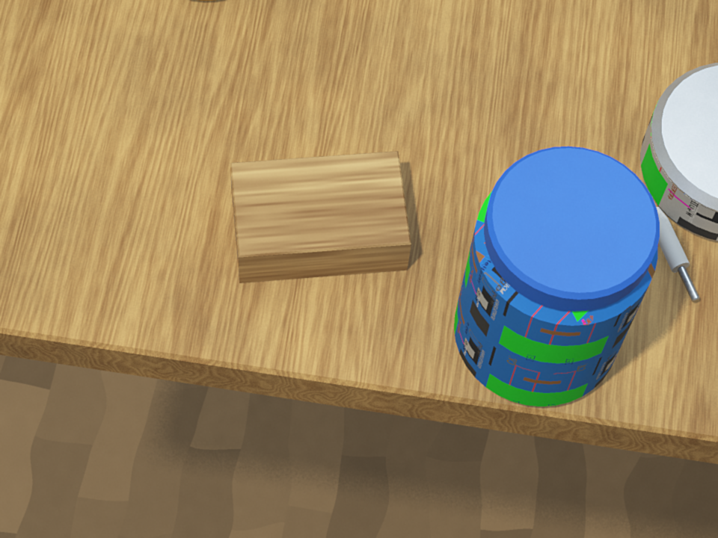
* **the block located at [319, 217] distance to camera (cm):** 76.1
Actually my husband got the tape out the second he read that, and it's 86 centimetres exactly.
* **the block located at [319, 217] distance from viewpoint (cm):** 86
